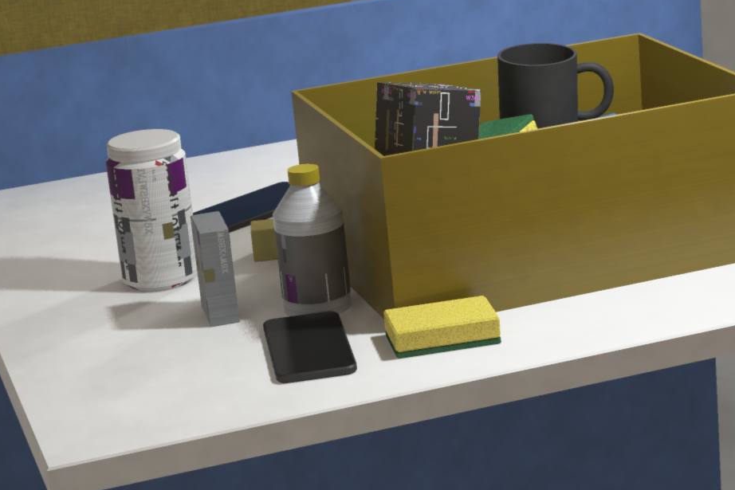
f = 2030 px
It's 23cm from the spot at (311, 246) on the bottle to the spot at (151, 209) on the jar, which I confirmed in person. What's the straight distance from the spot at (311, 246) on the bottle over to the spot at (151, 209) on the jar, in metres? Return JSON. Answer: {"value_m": 0.23}
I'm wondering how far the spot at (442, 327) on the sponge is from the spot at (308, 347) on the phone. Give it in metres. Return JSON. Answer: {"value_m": 0.14}
